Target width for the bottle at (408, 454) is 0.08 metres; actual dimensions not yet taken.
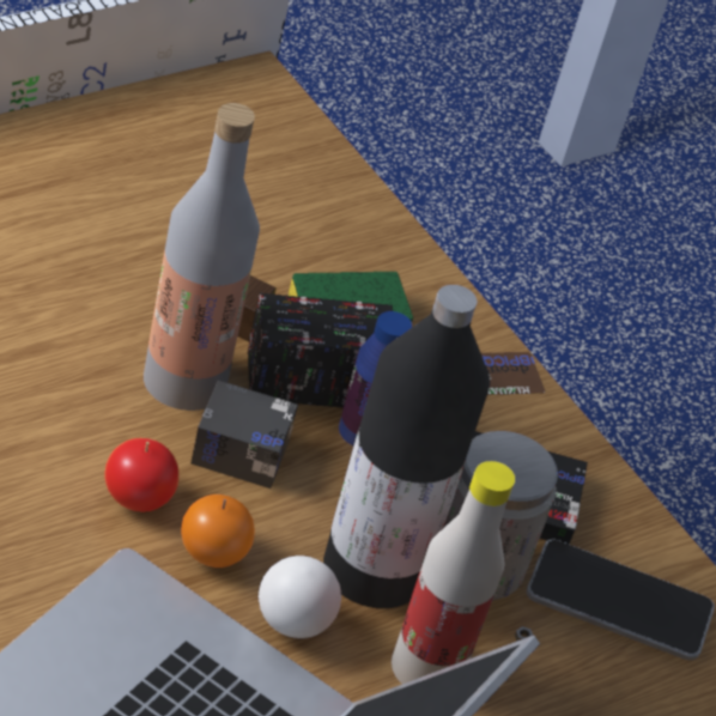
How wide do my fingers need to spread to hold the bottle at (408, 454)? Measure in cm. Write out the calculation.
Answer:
Distance from the camera ≈ 176.7 cm
Opposite edges: (359, 428), (463, 463)
Size in the image = √((463 − 359)² + (463 − 428)²) = 110 px
Focal length ≈ 2260 px
True size = distance from the camera × size in the image ÷ focal length = 176.7 × 110 ÷ 2260 = 8.6 cm
